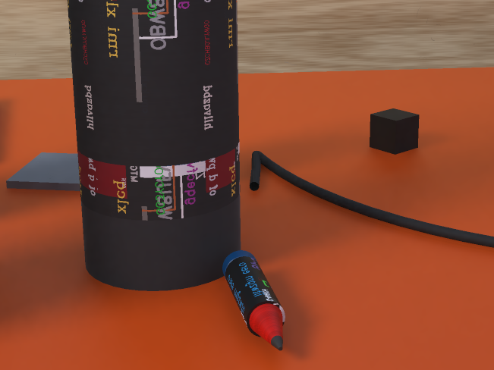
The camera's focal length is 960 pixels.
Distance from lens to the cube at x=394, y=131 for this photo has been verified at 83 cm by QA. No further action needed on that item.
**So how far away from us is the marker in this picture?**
About 51.6 cm.

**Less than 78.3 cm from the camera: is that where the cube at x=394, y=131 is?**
No.

